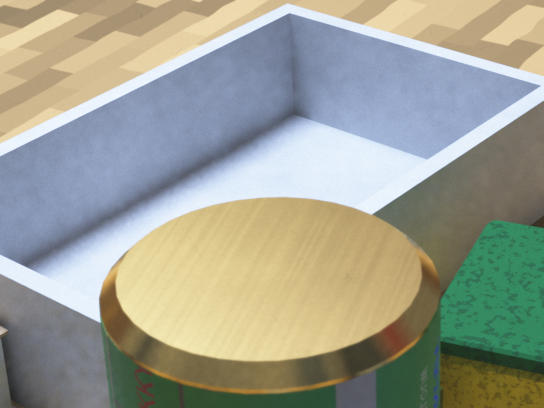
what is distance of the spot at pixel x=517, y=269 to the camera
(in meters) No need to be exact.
Close to 0.47 m.
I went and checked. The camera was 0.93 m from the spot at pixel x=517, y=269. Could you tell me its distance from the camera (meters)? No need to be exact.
That's 0.93 m.
